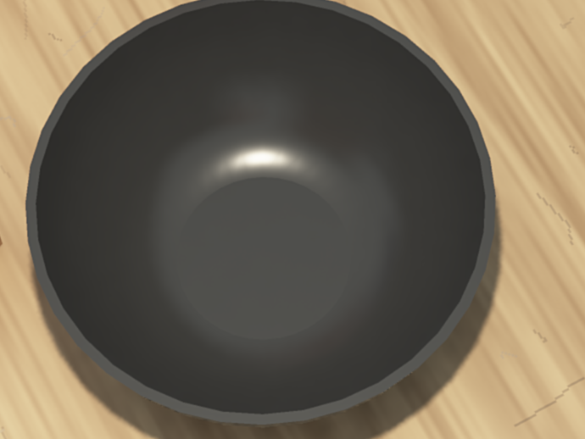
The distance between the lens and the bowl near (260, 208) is 70.6 cm.
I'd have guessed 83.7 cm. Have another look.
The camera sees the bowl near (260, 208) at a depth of 70.6 cm.
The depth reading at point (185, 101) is 70.3 cm.
